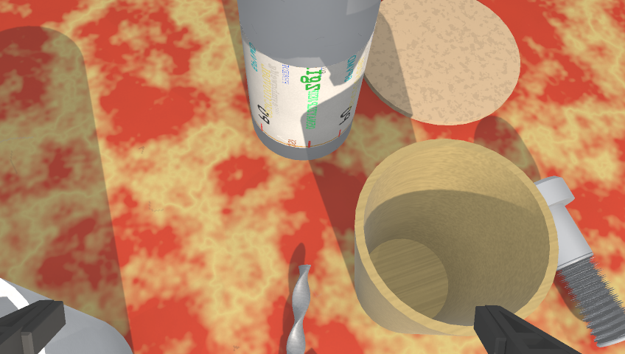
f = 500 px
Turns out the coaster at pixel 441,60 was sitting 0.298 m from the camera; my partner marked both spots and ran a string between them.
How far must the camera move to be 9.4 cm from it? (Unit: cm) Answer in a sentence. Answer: That comes to 20.4 cm.
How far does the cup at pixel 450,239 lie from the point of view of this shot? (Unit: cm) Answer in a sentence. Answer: The depth is 23.2 cm.
